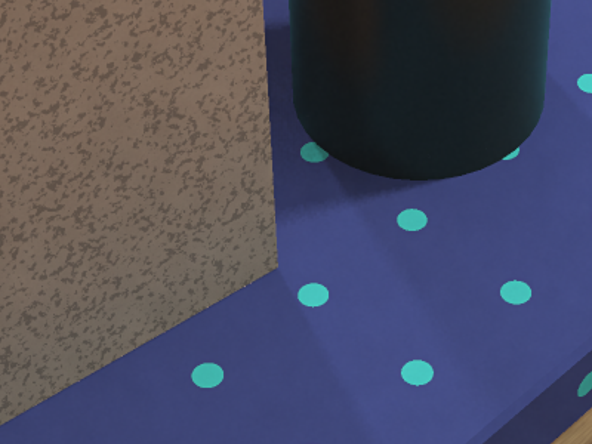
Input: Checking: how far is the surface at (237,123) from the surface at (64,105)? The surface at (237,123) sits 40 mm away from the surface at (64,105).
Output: 40 mm
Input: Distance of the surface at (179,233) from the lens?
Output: Roughly 378 mm
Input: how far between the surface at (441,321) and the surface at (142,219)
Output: Roughly 61 mm
